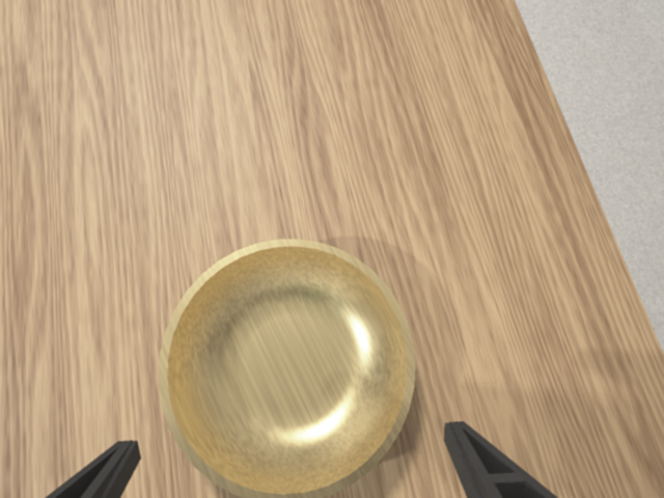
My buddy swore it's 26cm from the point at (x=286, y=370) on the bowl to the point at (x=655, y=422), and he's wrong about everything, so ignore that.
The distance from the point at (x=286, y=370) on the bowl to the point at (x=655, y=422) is 15.8cm.
